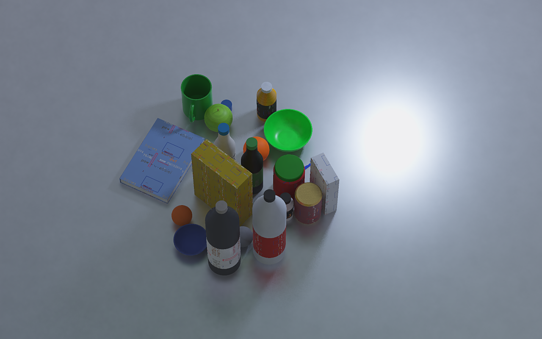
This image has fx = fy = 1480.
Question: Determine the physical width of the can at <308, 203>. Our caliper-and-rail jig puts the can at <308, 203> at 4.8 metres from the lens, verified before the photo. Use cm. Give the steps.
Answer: Distance ≈ 480.0 cm (your figure)
Endpoints: (294, 203), (321, 203)
Apparent size = 321 - 294 = 27 px
Actual size = distance · apparent size / focal length = 480.0 · 27 / 1480 = 8.8 cm
